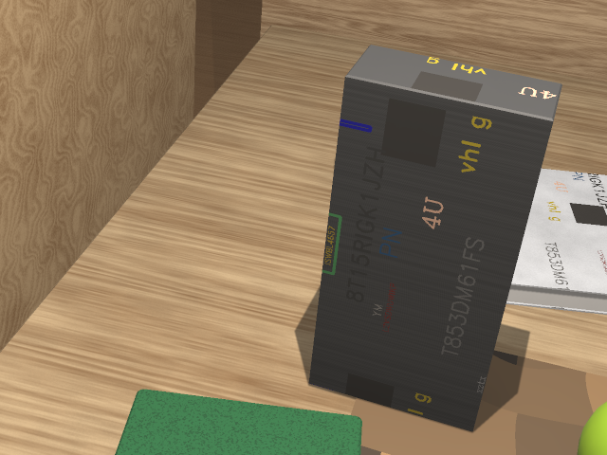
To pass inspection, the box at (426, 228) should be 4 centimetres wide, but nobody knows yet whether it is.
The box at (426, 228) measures 9 centimetres across.
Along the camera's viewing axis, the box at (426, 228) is 40 centimetres out.
